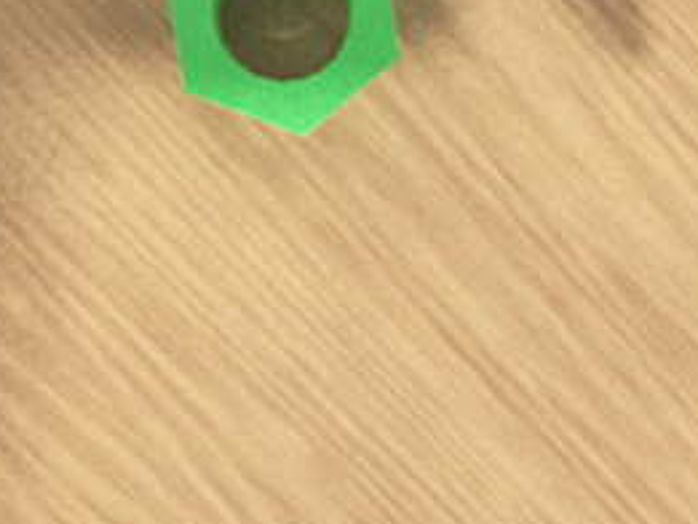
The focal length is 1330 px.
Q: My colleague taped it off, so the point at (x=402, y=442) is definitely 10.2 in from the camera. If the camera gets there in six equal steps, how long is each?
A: 1.7 in
